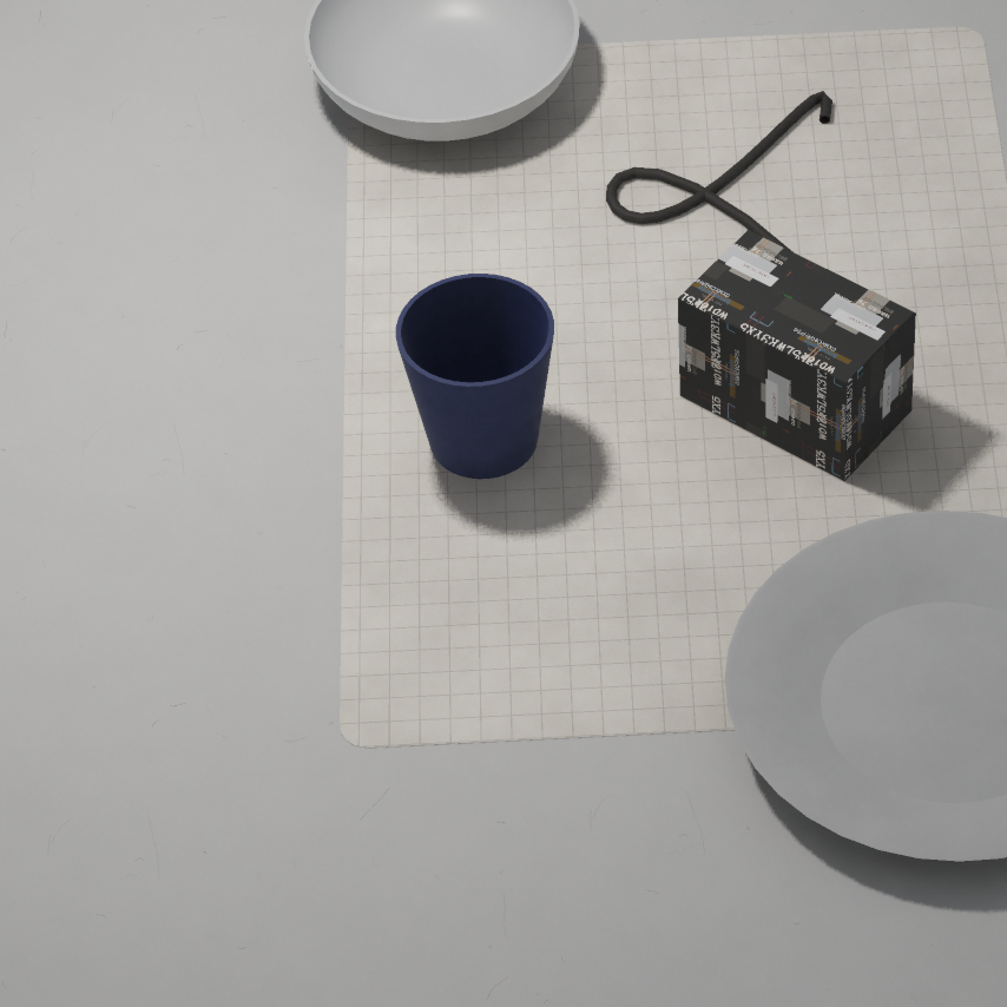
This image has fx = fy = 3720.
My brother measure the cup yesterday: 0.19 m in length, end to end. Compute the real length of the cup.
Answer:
0.19 m
